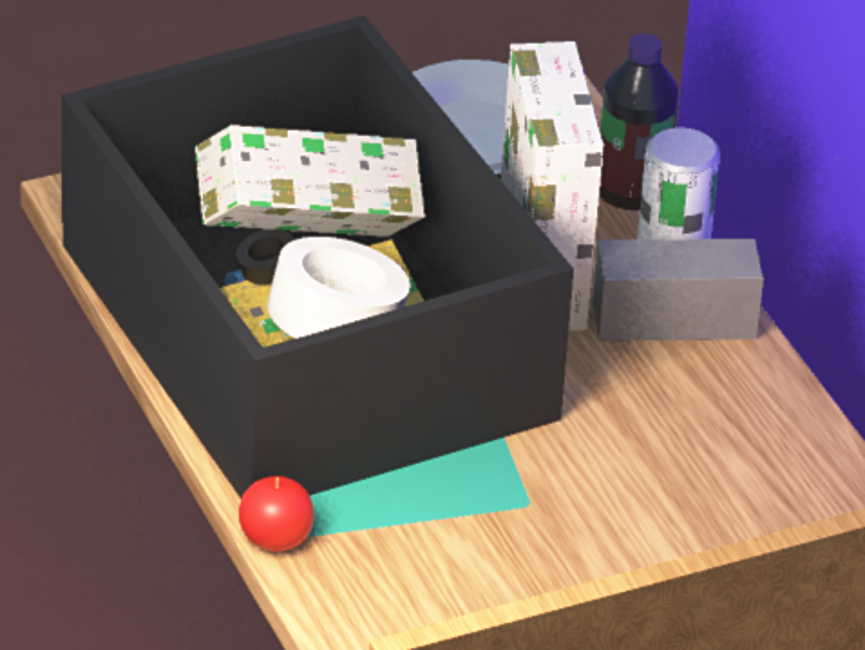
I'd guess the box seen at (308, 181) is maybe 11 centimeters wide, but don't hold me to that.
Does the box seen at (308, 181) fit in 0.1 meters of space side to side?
yes
